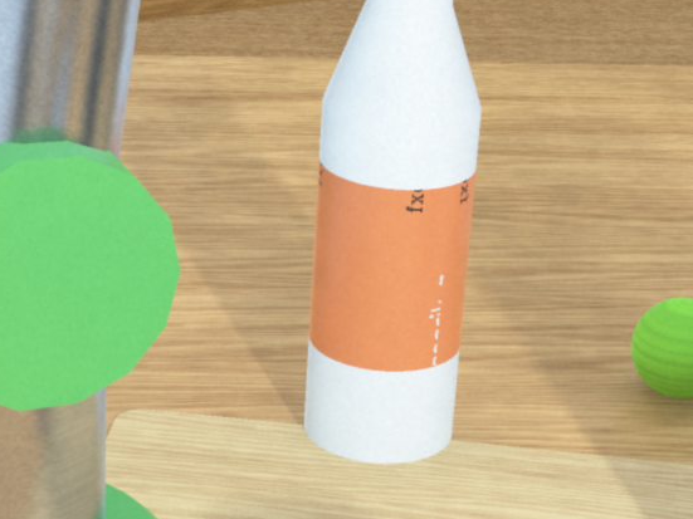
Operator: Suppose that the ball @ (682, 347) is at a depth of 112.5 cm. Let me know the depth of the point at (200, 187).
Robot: Around 140.8 cm
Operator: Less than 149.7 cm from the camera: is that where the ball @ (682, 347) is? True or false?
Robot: True
